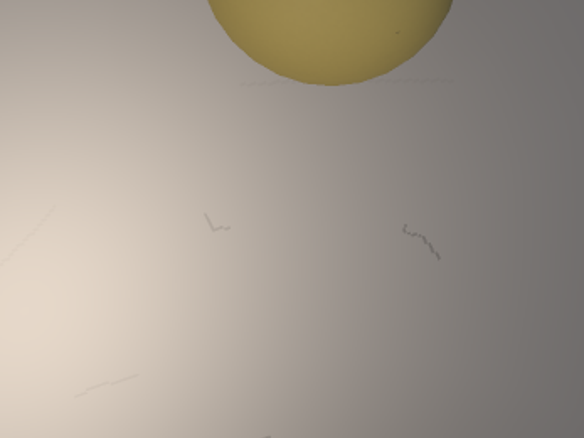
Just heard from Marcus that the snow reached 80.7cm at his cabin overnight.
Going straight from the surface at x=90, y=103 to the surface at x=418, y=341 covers 8.2cm.
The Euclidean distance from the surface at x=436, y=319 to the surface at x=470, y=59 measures 5.6cm.
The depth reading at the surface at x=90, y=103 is 21.9cm.
